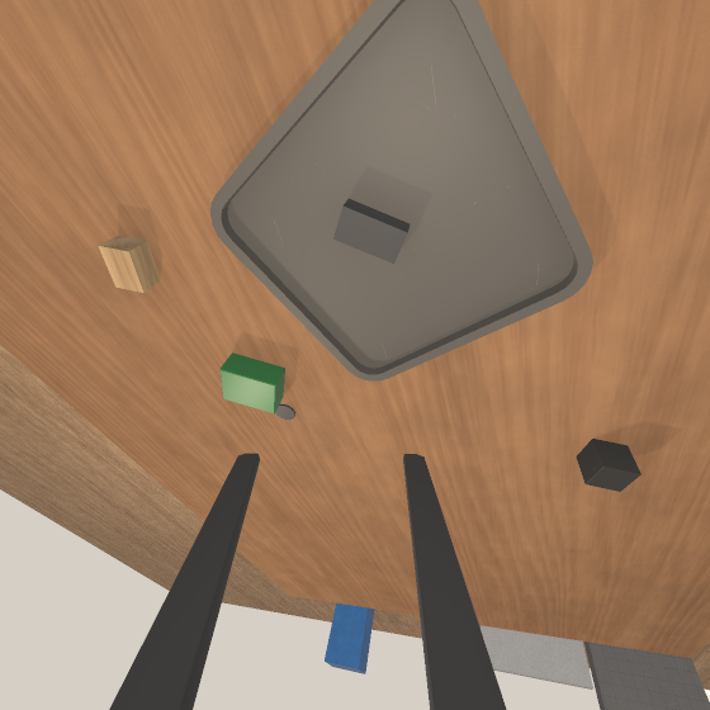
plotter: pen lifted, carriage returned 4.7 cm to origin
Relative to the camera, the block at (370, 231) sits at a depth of 20.4 cm.
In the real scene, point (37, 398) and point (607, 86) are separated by 269.8 cm, point to point.
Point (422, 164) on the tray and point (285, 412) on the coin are 26.8 cm apart.
